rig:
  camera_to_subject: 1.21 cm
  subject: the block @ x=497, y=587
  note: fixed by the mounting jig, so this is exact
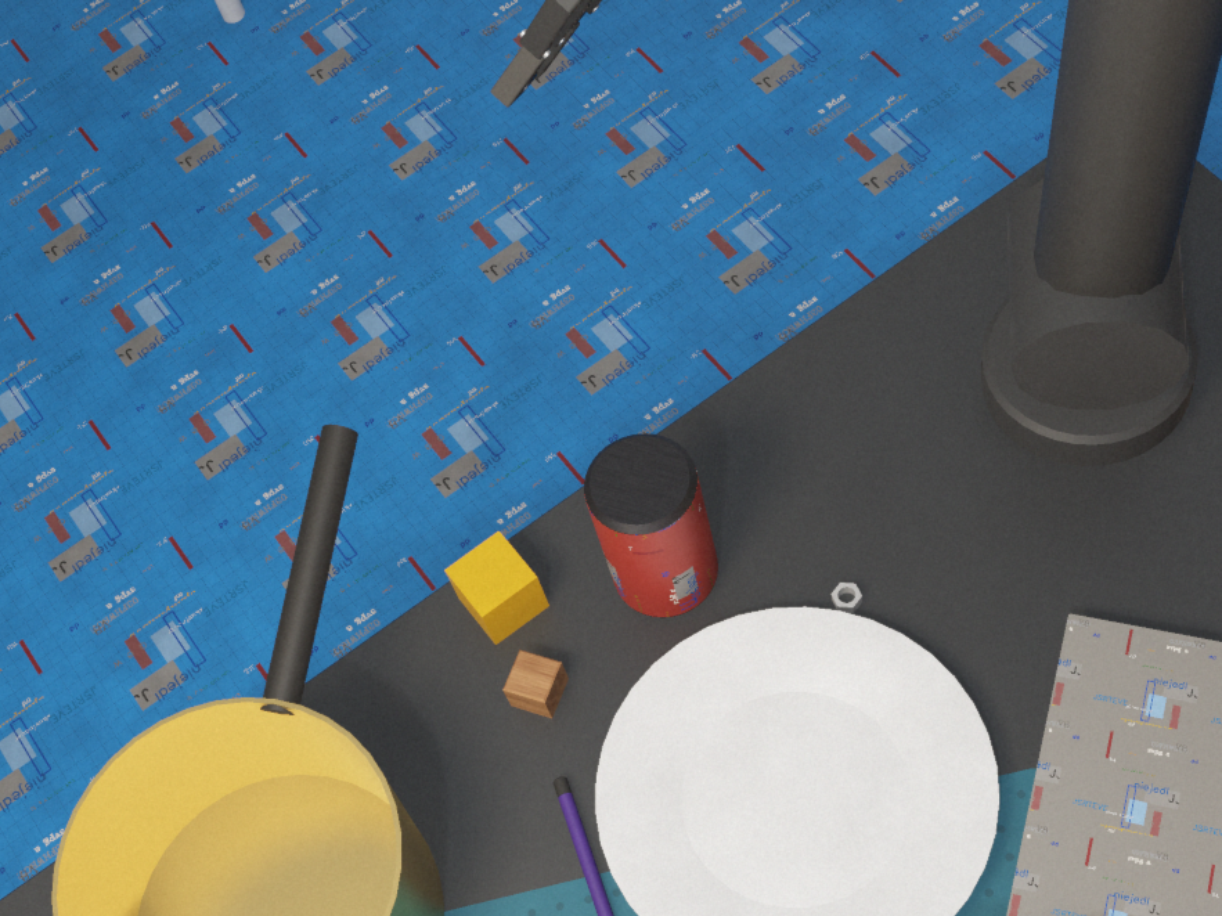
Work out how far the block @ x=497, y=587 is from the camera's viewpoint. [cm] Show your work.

1.21 cm can't be right, so I'll go by the picture.
Real size ~ 4.4 cm
Edges: (468, 608), (526, 566)
Size in the image = sqrt((526 - 468)**2 + (608 - 566)**2) = 72 px
Focal length ~ 1980 px
Depth = focal length * real size / size in the image = 1980 * 4.4 / 72 = 121.0 cm
